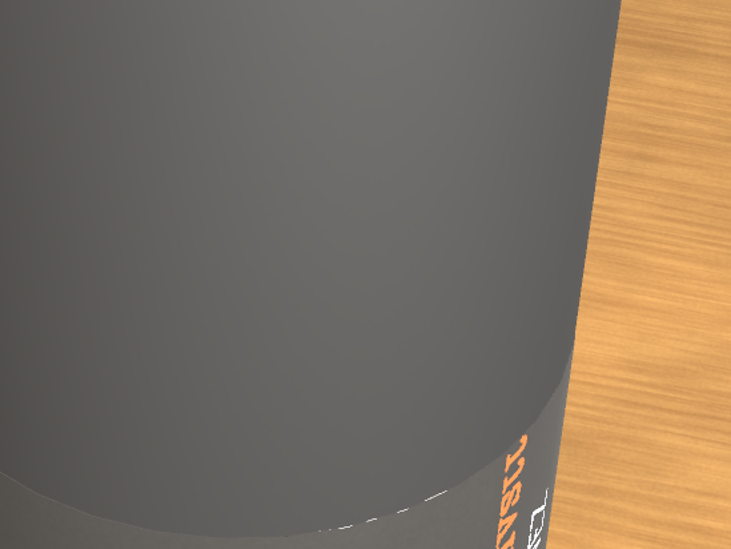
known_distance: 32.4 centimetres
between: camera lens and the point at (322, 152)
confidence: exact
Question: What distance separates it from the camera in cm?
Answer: The answer is 32.4 centimetres.

